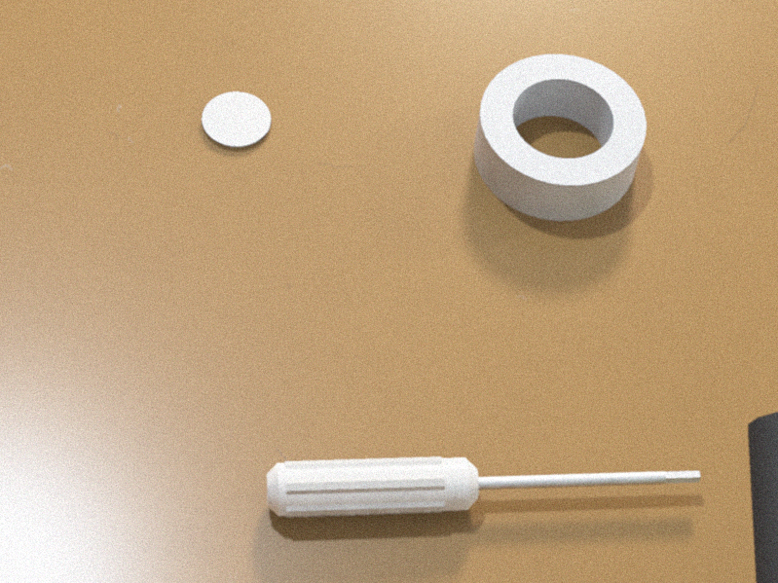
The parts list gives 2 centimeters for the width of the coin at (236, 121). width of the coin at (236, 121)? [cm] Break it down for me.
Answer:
Real size ≈ 2.0 cm (as stated)
No estimate is needed, so the answer is 2.0 cm.
